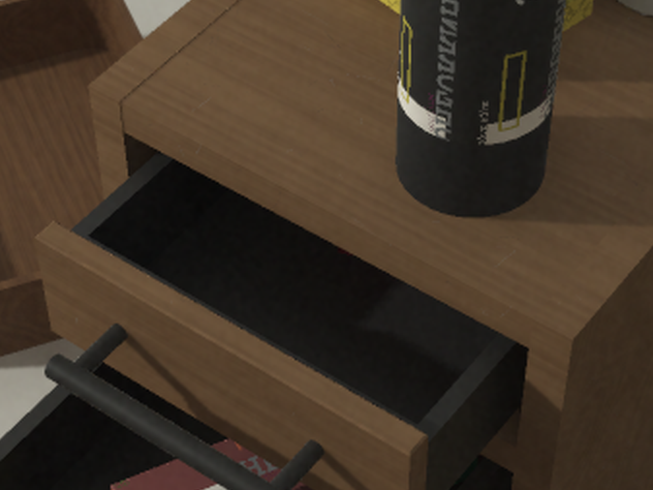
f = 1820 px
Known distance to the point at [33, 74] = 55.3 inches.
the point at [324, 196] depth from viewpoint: 28.6 inches.
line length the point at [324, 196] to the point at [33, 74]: 28.4 inches.
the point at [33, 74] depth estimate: 55.3 inches.
